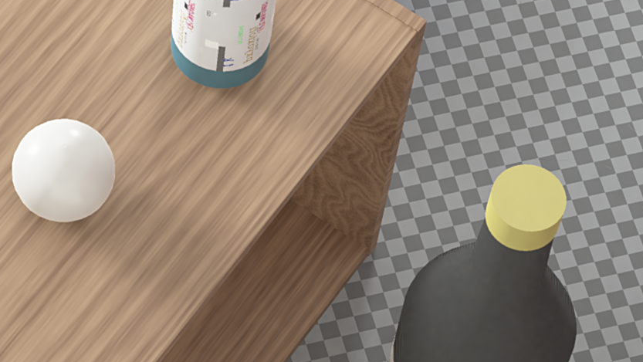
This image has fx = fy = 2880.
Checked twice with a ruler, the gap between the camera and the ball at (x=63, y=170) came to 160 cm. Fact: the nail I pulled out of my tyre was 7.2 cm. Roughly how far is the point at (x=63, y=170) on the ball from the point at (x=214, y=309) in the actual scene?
36.9 cm
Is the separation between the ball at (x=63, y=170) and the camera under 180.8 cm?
Yep
